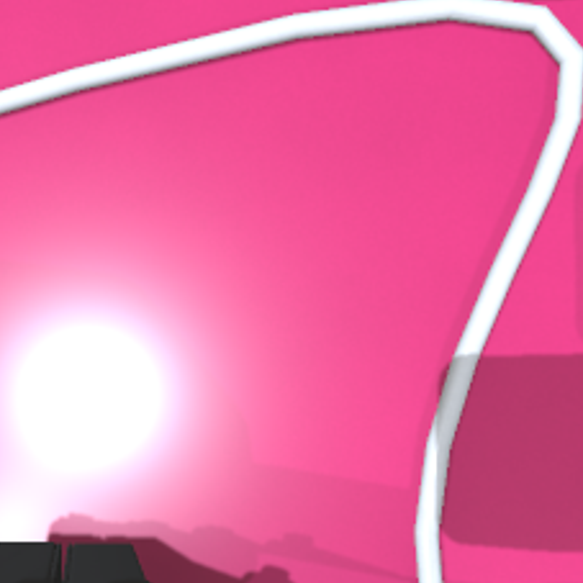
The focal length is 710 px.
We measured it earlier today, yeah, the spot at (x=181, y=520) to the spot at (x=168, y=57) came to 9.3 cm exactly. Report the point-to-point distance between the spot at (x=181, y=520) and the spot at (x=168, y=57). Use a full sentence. As the crow flies, the spot at (x=181, y=520) to the spot at (x=168, y=57) is 9.3 cm.
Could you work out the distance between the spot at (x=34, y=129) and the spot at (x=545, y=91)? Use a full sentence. The distance from the spot at (x=34, y=129) to the spot at (x=545, y=91) is 9.9 cm.
